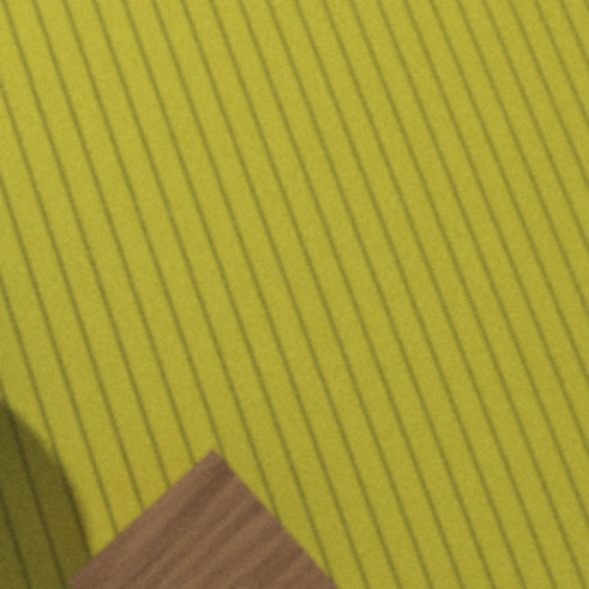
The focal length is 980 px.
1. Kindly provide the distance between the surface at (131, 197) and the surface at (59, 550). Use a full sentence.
As the crow flies, the surface at (131, 197) to the surface at (59, 550) is 0.099 metres.
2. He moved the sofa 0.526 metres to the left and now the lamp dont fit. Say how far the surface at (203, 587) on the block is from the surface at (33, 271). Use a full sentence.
As the crow flies, the surface at (203, 587) on the block to the surface at (33, 271) is 0.104 metres.
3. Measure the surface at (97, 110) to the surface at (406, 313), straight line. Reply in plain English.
Straight-line distance, the surface at (97, 110) to the surface at (406, 313): 0.108 metres.
